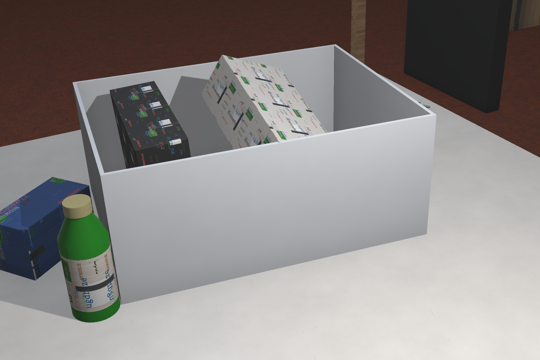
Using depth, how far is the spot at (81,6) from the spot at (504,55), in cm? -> 294.9
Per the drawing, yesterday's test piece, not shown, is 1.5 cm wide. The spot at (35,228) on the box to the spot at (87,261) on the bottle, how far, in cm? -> 13.1
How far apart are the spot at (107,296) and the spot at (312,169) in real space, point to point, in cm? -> 27.4
